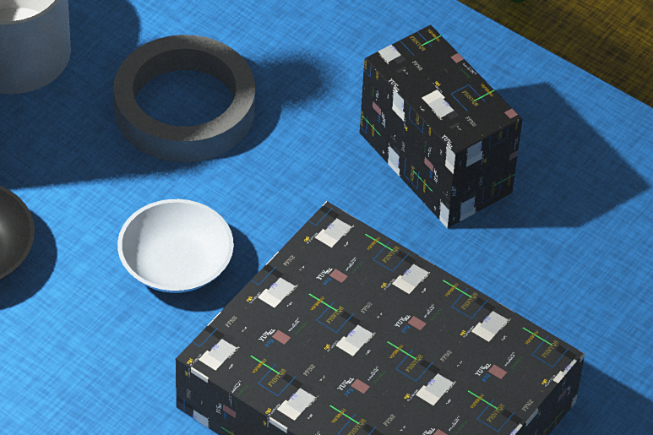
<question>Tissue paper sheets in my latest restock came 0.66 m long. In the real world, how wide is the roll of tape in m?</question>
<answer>0.1 m</answer>
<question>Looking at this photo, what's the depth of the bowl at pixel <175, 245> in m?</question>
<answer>1.9 m</answer>
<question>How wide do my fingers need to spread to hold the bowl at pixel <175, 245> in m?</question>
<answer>0.08 m</answer>
